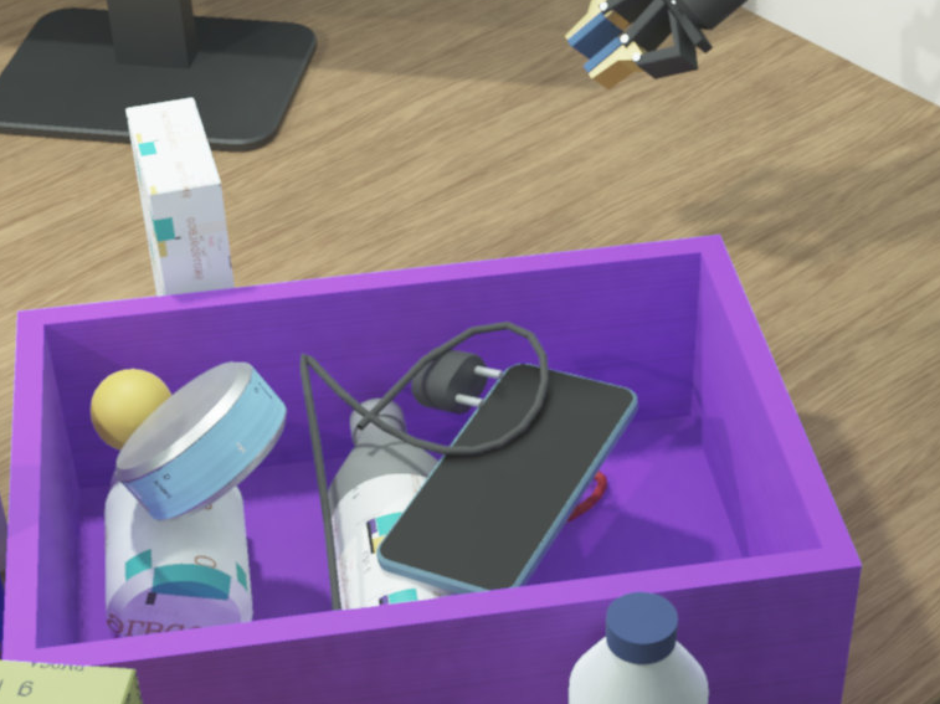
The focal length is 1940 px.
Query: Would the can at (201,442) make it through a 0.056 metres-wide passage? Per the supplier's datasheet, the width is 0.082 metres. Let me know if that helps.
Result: no
